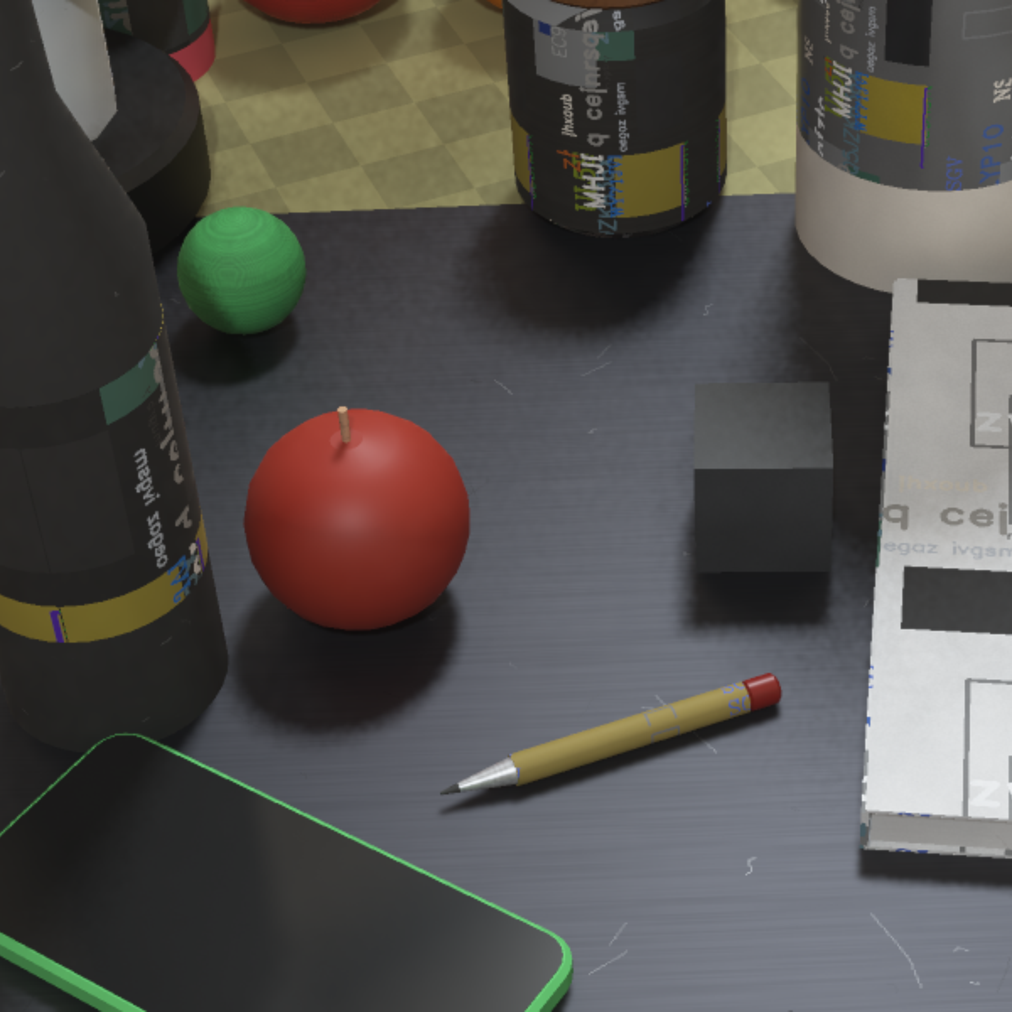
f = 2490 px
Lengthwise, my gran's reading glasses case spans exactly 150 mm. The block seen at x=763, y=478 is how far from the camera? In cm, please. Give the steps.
Physical size: about 5.2 cm
Endpoints: (763, 383), (763, 570)
Size in the image = 570 - 383 = 187 px
Depth = focal length * physical size / size in the image = 2490 * 5.2 / 187 = 69.2 cm
